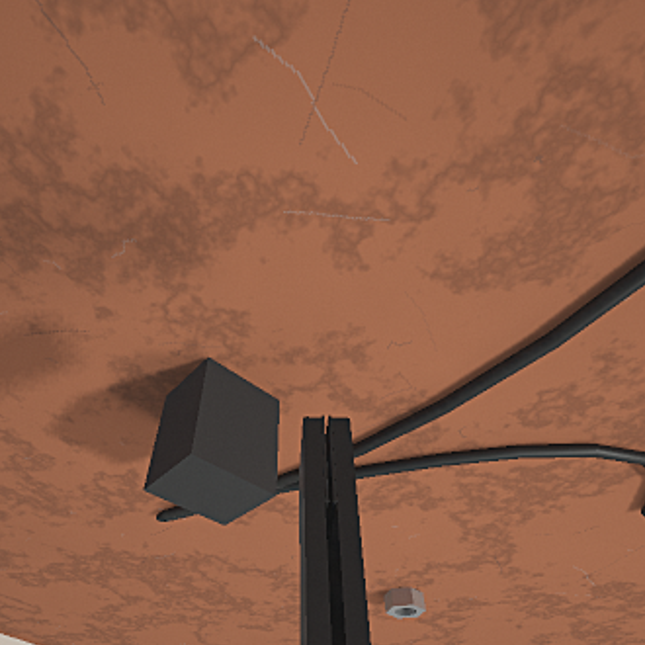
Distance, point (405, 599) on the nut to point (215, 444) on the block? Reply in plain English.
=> The segment joining point (405, 599) on the nut and point (215, 444) on the block has a length of 25.7 centimeters.
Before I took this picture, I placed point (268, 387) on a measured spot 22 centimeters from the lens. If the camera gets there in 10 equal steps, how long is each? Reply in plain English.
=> It works out to 2.2 centimeters.
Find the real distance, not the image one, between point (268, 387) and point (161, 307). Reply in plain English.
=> Straight-line distance, point (268, 387) to point (161, 307): 5.9 centimeters.
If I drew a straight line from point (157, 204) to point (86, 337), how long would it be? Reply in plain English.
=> The 3D distance between point (157, 204) and point (86, 337) comes to 6.9 centimeters.
